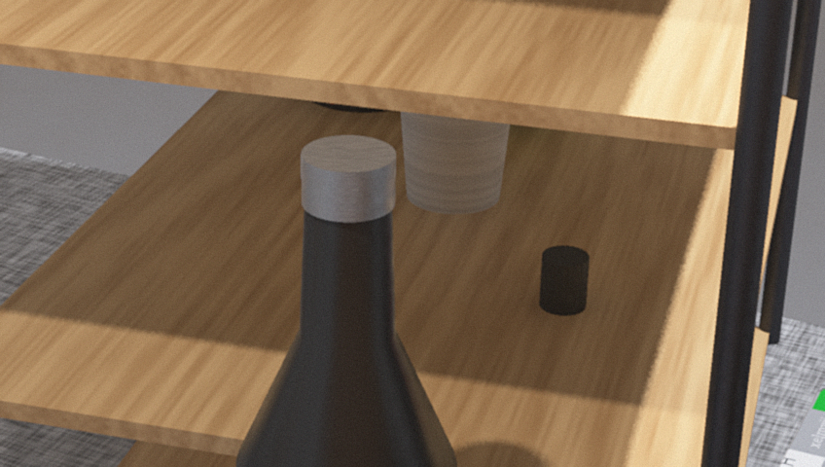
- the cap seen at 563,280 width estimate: 0.02 m
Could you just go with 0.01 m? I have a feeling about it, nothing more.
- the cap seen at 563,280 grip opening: 0.02 m
